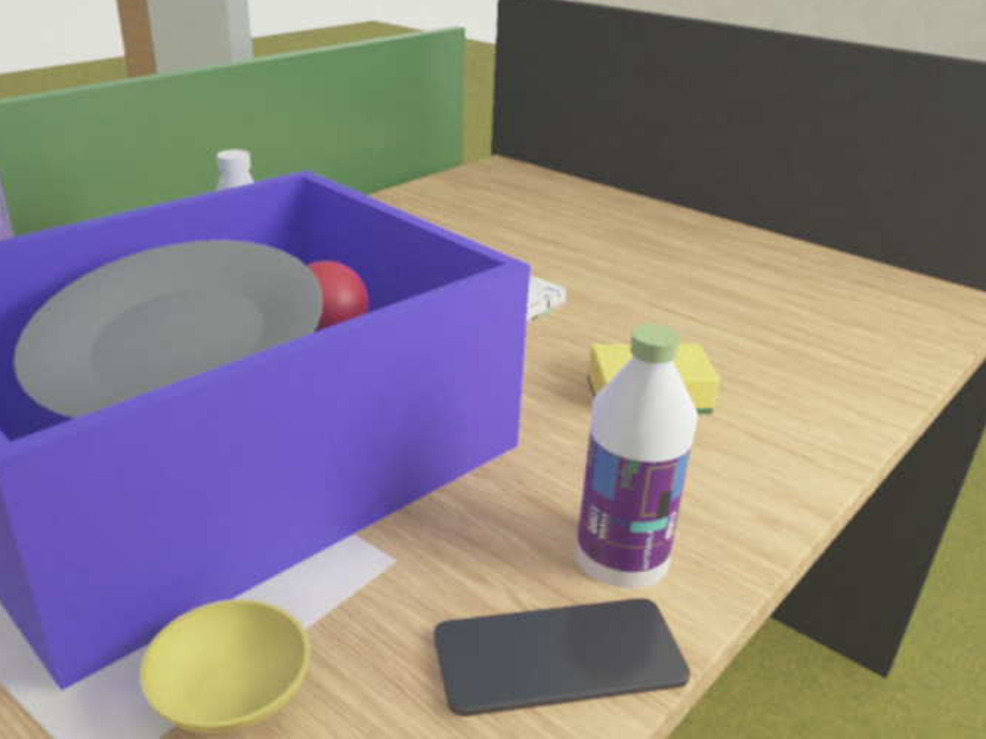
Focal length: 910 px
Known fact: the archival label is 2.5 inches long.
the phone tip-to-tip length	6.1 inches
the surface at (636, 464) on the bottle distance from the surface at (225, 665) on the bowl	11.4 inches
